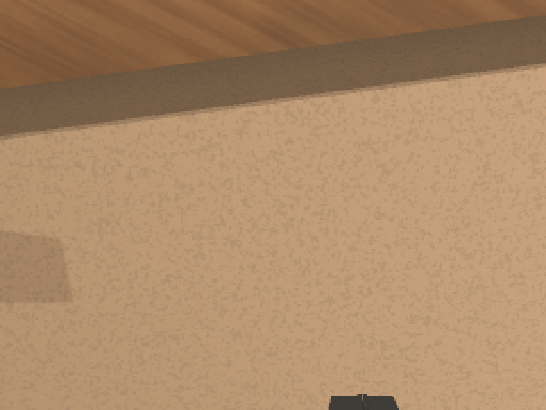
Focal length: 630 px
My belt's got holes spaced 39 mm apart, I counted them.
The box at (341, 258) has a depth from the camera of 169 mm.
